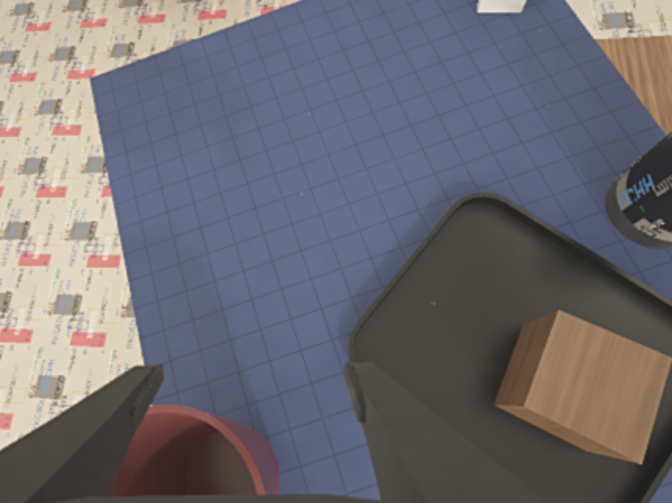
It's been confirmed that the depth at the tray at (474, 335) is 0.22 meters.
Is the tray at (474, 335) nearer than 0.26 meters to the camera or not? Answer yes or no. yes
